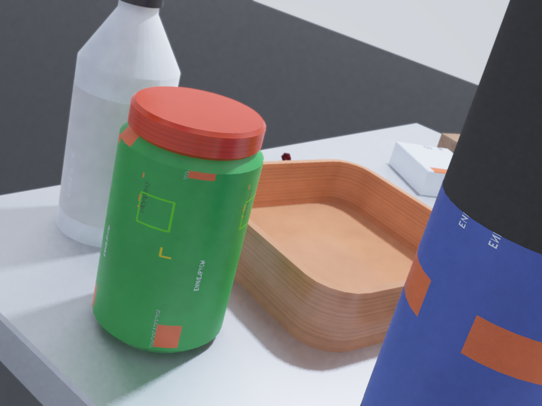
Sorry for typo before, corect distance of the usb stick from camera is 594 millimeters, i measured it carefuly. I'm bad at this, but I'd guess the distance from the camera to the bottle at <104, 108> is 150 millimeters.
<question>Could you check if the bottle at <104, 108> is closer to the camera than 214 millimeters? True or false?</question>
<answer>False.</answer>
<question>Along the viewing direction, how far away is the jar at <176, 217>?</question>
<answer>Seen from the camera, the jar at <176, 217> lies at a depth of 351 millimeters.</answer>
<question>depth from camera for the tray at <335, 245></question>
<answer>The tray at <335, 245> is at a depth of 566 millimeters.</answer>
